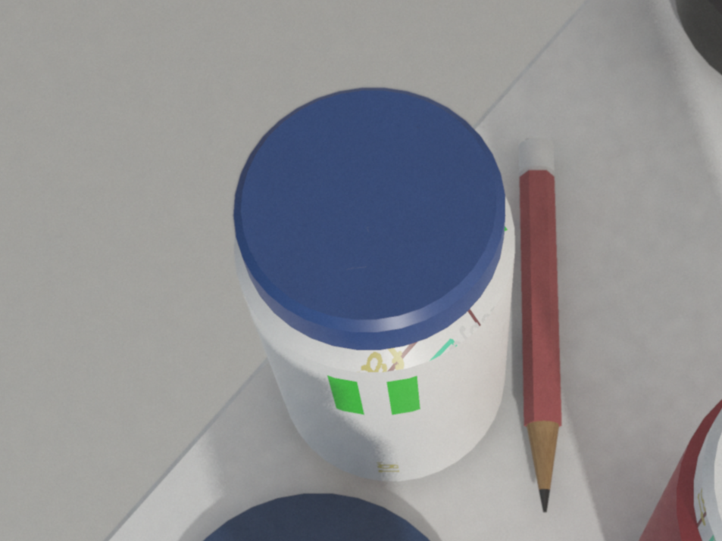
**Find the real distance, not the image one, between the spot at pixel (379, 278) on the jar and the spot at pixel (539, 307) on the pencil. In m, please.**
~0.12 m

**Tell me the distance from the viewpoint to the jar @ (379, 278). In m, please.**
~0.29 m

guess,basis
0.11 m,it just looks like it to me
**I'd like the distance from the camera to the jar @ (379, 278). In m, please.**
~0.29 m

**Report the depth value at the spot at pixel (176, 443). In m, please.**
~1.33 m

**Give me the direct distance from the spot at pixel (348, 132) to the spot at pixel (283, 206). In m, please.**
~0.02 m

